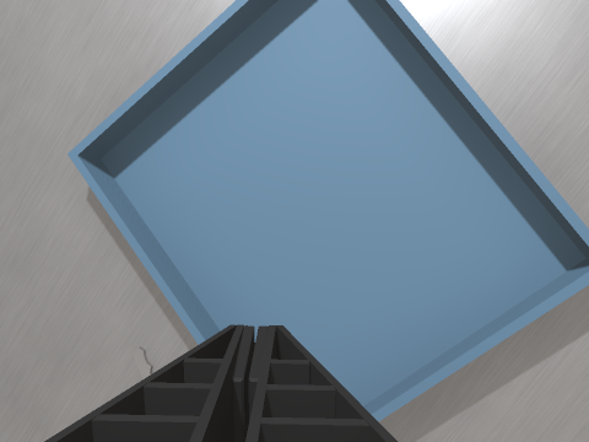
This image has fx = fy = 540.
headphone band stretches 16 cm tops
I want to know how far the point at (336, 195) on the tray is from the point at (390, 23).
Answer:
9.3 cm
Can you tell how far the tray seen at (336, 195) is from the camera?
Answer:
29 cm
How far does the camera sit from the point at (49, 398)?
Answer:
33.5 cm
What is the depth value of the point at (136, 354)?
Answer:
31.8 cm
